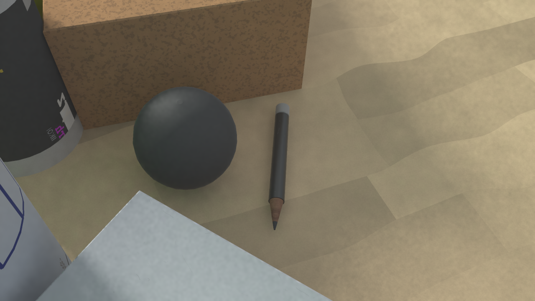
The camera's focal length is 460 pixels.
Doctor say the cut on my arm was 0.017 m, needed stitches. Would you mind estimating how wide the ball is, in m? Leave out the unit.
0.054

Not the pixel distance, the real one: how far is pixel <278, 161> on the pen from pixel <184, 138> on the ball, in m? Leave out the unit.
0.066

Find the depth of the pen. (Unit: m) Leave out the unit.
0.273

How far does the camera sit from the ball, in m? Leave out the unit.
0.229

